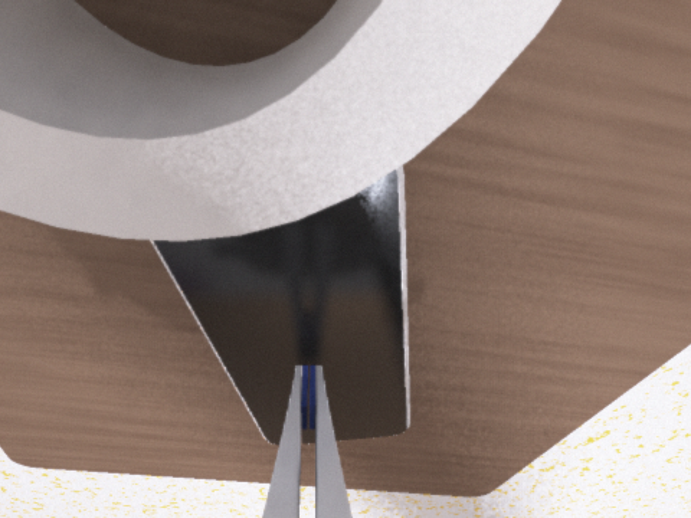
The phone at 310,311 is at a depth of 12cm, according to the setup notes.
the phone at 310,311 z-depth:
12cm.
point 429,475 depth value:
23.4cm.
